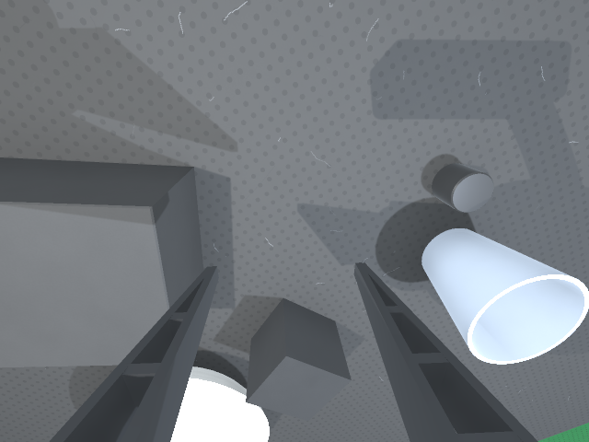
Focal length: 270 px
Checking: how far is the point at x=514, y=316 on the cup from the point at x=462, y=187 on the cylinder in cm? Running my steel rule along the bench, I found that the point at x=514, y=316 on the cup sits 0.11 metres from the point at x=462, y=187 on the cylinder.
11 cm.
